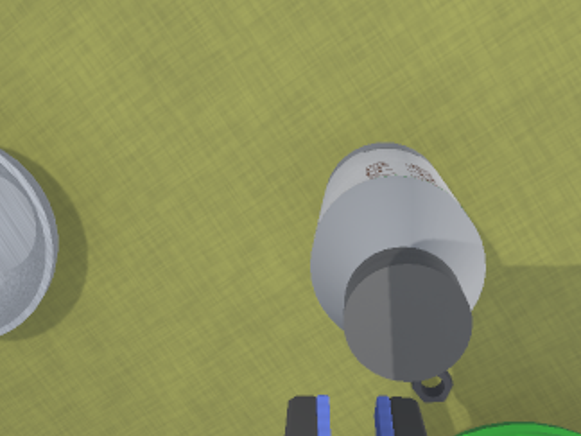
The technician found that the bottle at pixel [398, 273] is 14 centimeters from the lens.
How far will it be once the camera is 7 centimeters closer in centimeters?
7 centimeters
